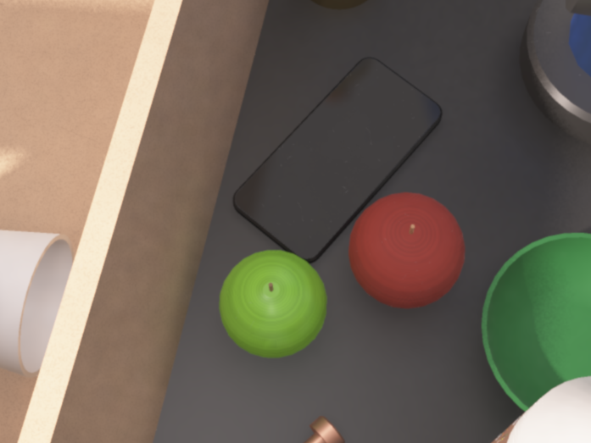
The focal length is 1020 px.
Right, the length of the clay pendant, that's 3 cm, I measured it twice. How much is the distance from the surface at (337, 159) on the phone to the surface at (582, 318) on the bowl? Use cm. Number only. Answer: 19.2
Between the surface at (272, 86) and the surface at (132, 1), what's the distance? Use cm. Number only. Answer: 12.2
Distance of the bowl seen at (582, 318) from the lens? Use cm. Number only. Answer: 64.9
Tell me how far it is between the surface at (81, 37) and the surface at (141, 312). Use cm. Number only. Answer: 27.6
